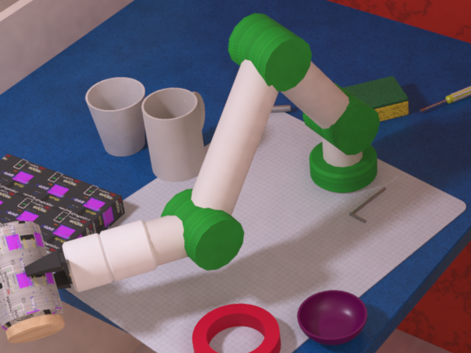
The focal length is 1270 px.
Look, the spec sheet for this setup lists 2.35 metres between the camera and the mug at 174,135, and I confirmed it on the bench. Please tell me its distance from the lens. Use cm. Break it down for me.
Distance = 235.0 cm (from the question)
There's nothing to calculate: the depth is 235.0 cm.
